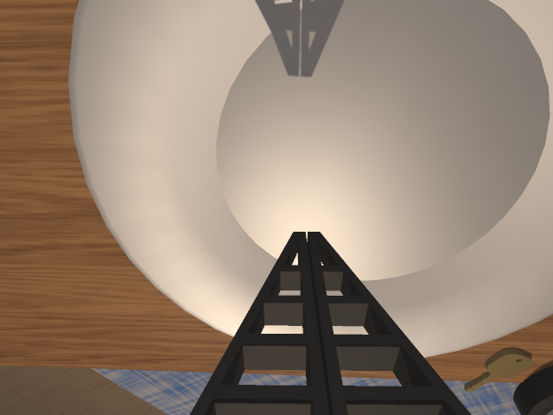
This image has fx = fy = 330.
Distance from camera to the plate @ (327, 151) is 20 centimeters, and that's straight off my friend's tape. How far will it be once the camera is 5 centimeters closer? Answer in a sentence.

It works out to 15 centimeters.

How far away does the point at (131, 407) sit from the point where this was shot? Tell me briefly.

296.1 centimeters.

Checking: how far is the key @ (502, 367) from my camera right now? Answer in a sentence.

The depth is 31.2 centimeters.

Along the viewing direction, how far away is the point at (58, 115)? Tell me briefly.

20.1 centimeters.

